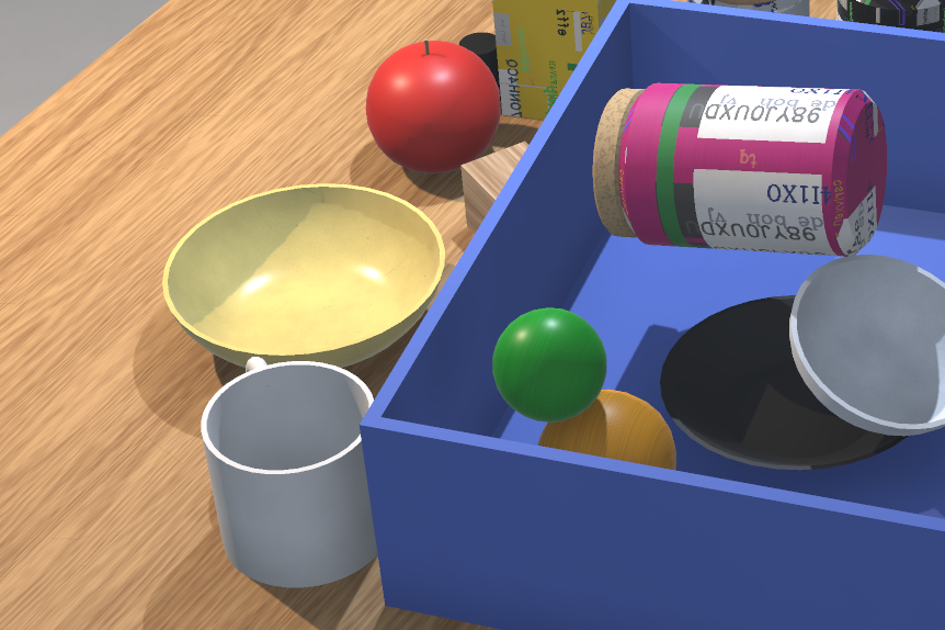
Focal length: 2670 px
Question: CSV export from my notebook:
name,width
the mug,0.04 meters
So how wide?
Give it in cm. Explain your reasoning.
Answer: Actual size = 4.0 cm (given)
No estimate is needed, so the answer is 4.0 cm.
